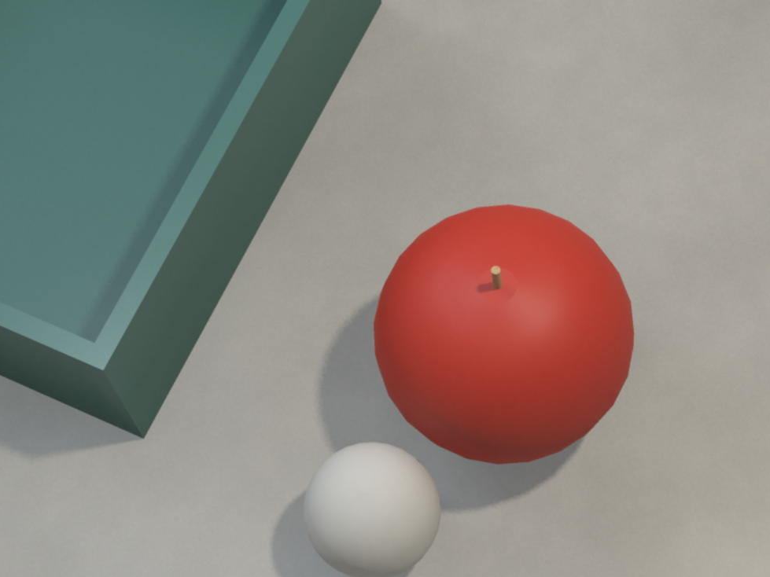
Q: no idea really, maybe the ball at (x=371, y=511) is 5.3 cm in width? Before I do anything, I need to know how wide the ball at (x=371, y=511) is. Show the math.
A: Depth ≈ 60.0 cm
Edges: (309, 483), (434, 538)
Size in the image = √((434 - 309)² + (538 - 483)²) = 137 px
Focal length ≈ 2100 px
Real size = depth · size in the image / focal length = 60.0 · 137 / 2100 = 3.9 cm
